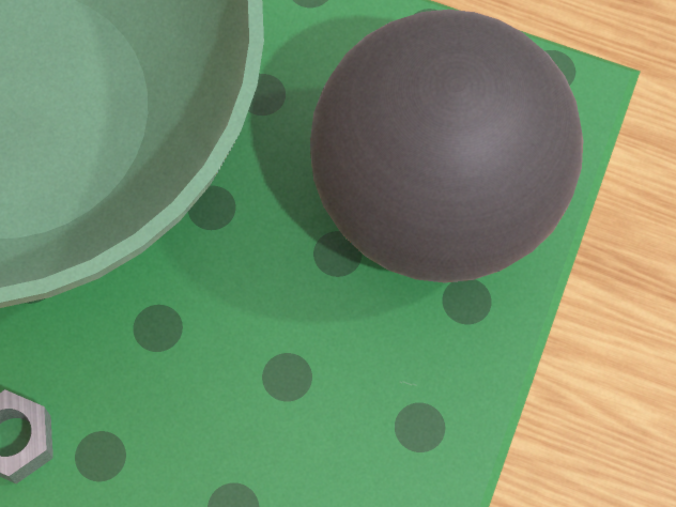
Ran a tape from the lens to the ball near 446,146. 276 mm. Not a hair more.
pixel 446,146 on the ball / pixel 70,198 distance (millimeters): 95
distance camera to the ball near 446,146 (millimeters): 276
